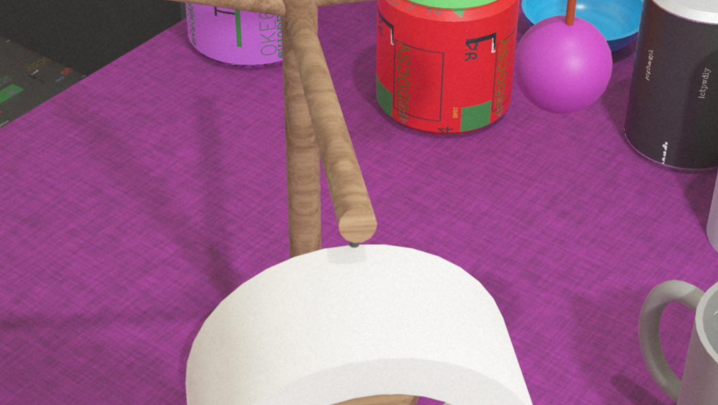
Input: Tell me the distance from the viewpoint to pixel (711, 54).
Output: 77.2 cm from the camera.
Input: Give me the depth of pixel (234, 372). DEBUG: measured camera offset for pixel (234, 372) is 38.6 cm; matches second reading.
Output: 38.6 cm from the camera.
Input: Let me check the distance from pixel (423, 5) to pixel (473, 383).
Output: 45.5 cm
